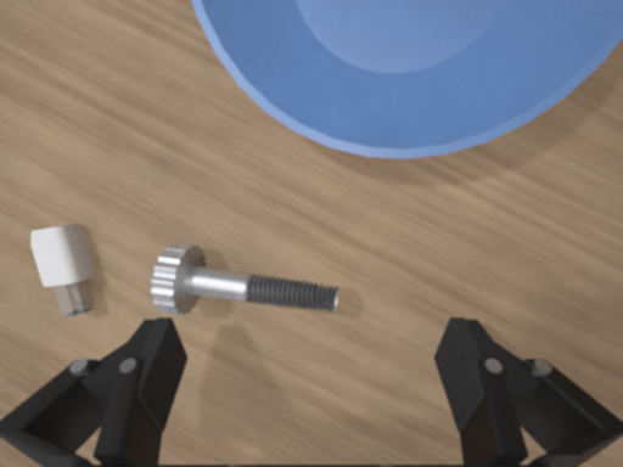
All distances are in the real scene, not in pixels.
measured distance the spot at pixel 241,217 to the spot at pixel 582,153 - 5.3 inches.
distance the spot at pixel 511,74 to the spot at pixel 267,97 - 3.1 inches.
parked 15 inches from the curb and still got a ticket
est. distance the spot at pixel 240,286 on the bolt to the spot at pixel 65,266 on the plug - 3.1 inches.
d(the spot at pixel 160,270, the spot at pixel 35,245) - 2.6 inches.
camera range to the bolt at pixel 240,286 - 4.9 inches.
